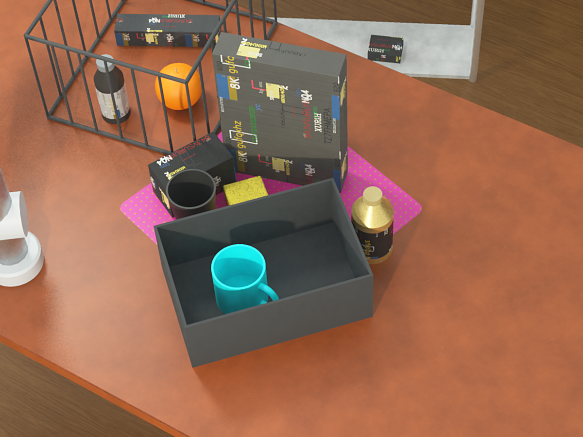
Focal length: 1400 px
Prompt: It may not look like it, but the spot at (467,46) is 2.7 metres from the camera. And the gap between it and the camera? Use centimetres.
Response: 270cm

